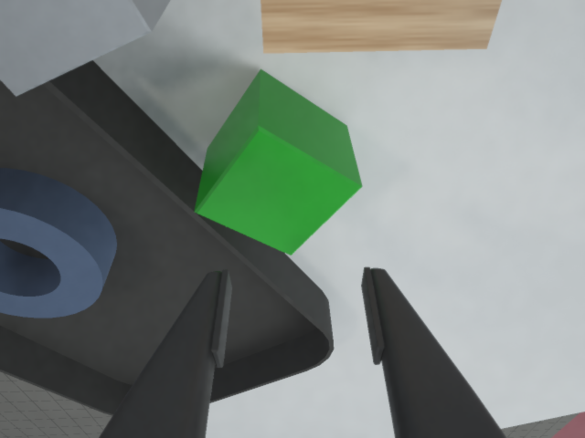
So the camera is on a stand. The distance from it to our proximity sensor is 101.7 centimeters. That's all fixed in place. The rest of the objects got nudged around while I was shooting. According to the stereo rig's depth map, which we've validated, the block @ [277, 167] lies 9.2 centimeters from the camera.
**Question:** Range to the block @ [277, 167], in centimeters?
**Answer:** 9.2 centimeters

